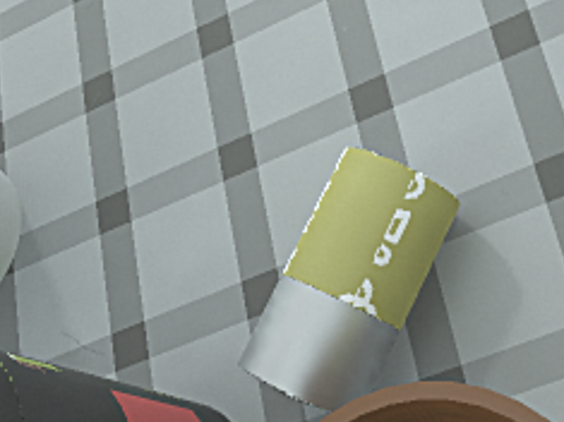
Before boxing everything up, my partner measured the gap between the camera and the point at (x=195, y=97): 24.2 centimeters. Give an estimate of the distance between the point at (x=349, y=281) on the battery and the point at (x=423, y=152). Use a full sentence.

The straight-line distance between the point at (x=349, y=281) on the battery and the point at (x=423, y=152) is 4.2 centimeters.

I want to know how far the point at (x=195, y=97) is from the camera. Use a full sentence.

Seen from the camera, the point at (x=195, y=97) lies at a depth of 24.2 centimeters.

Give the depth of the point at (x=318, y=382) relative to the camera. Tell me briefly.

The point at (x=318, y=382) sits 17.6 centimeters from the camera.

